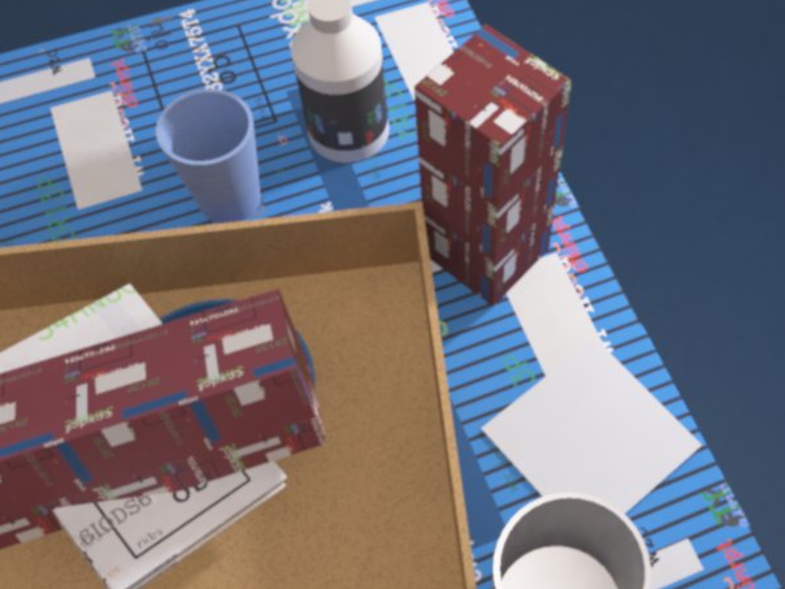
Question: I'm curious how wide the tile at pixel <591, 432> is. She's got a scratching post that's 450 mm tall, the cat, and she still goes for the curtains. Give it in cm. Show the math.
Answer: Depth ≈ 73.5 cm
Edges: (534, 488), (644, 388)
Apparent size = √((644 − 534)² + (488 − 388)²) = 149 px
Focal length ≈ 1060 px
True size = depth × apparent size / focal length = 73.5 × 149 / 1060 = 10.3 cm
